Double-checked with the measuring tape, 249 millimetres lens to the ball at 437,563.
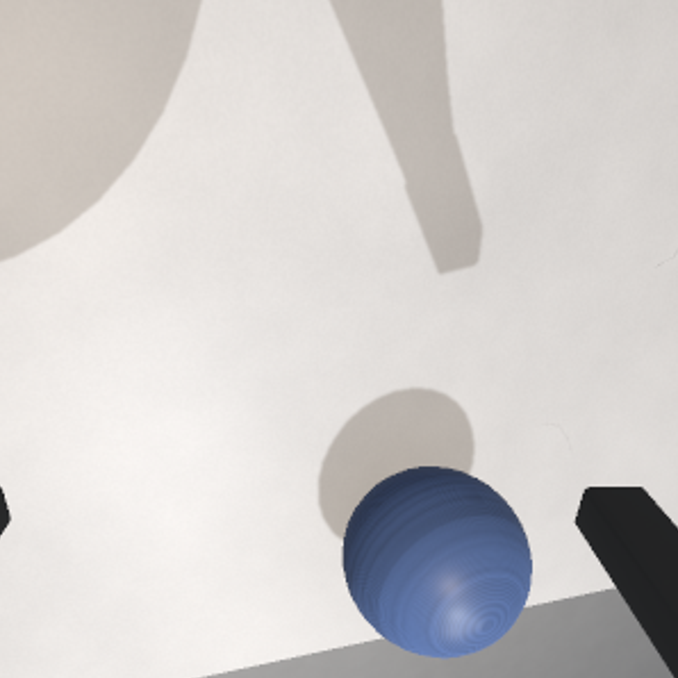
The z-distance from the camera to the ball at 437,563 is 249 millimetres.
